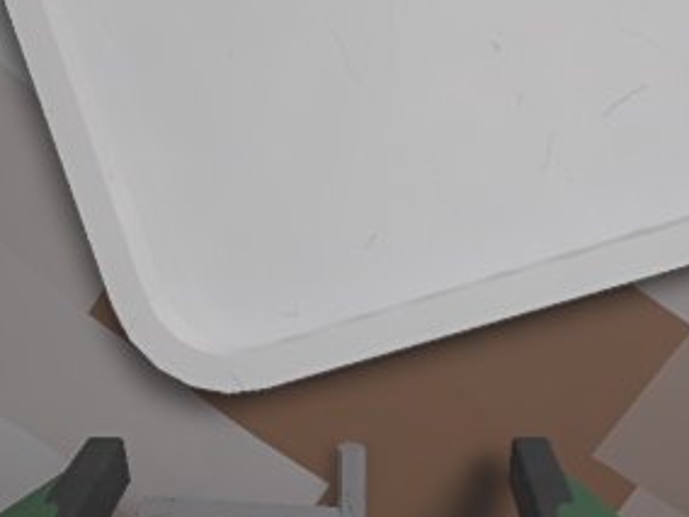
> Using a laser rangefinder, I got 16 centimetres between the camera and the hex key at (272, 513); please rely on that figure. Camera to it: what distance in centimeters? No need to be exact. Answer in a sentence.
Relative to the camera, the hex key at (272, 513) sits at a depth of 16 centimetres.
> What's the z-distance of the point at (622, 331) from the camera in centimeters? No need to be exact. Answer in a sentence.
Relative to the camera, the point at (622, 331) sits at a depth of 15 centimetres.
